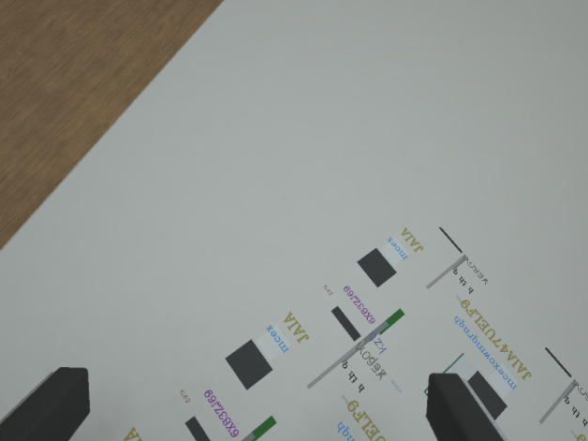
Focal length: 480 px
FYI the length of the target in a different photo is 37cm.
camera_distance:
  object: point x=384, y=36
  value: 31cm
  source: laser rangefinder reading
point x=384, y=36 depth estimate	31cm
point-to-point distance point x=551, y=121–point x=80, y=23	100cm
